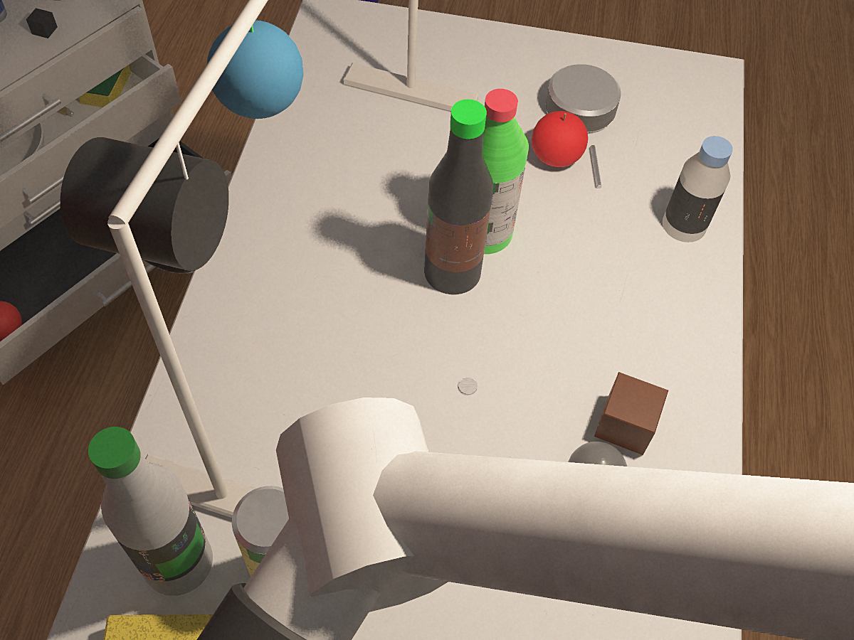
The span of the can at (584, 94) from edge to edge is 0.086 meters.
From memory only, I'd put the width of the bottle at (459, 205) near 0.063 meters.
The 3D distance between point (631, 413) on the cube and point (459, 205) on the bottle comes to 0.245 meters.
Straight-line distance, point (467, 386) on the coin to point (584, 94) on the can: 0.397 meters.
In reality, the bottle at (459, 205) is 0.058 meters wide.
